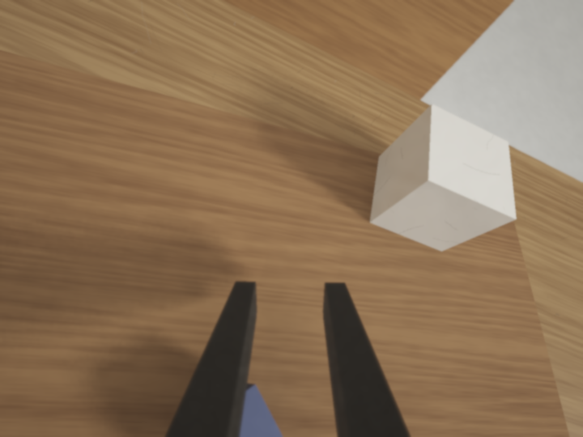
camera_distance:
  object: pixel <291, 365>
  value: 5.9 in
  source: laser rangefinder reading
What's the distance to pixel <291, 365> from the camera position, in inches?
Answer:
5.9 in
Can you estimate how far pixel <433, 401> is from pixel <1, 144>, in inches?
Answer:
9.2 in
